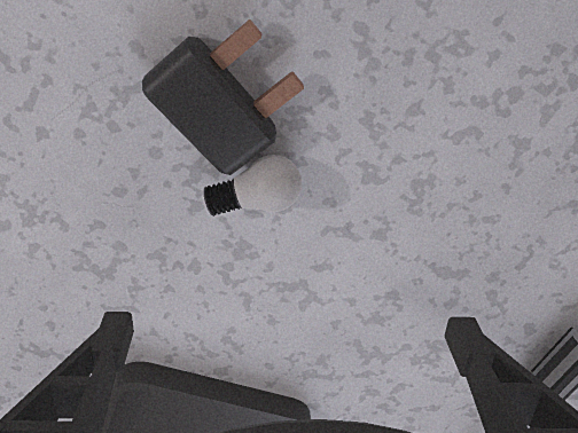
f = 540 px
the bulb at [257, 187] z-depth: 190 mm
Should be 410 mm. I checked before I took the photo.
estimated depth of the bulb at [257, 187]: 410 mm
